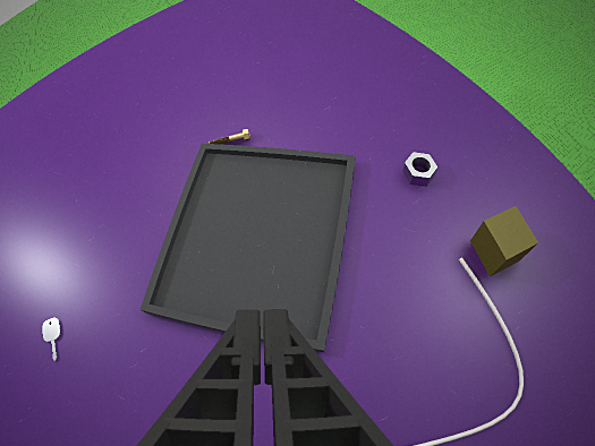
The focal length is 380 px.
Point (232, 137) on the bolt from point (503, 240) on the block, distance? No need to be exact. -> 0.32m
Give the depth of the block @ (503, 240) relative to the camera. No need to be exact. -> 0.31m
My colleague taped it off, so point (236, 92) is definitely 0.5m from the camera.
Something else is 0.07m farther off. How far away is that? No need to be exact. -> 0.57m
